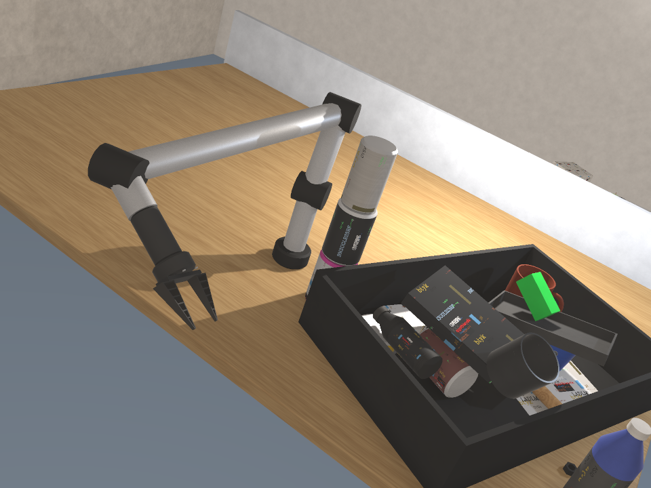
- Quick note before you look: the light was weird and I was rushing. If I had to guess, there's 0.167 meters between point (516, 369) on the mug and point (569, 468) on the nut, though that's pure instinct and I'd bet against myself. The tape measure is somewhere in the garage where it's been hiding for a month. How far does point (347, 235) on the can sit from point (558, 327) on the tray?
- 0.463 meters.
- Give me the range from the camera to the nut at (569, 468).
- 1.091 meters.
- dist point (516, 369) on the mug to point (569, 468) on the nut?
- 0.211 meters.
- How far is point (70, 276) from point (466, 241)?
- 1.617 meters.
